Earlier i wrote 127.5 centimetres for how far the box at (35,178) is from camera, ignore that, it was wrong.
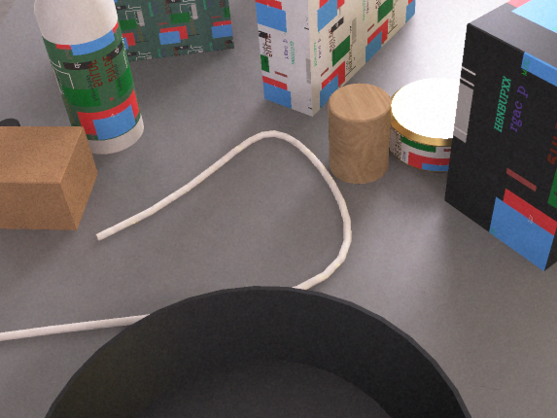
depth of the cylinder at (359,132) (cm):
56.6
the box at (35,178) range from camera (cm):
55.7
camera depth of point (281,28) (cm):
62.2
